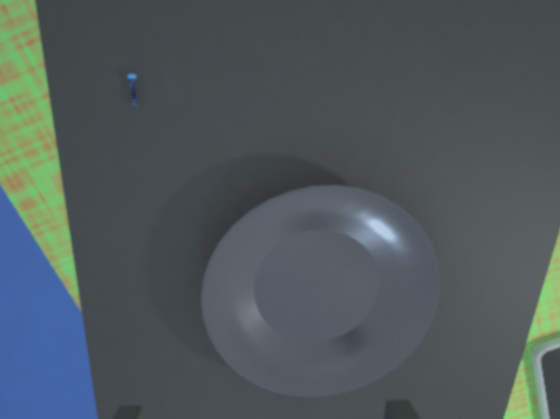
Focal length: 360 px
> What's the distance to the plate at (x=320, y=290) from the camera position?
~26.3 centimeters
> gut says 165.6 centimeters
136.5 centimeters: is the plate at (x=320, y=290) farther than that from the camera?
No
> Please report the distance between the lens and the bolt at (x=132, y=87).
~21.1 centimeters
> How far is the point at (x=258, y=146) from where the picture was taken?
~23.2 centimeters
